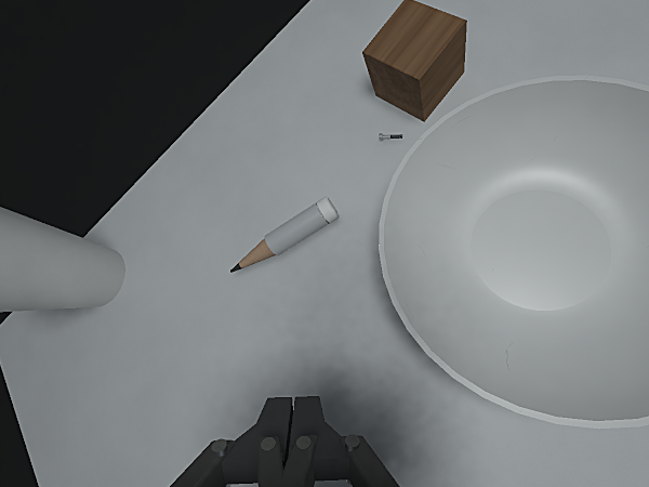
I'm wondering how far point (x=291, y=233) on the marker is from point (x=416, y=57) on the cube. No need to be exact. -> 14 cm
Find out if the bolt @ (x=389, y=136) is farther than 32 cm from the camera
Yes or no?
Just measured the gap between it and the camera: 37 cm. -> yes
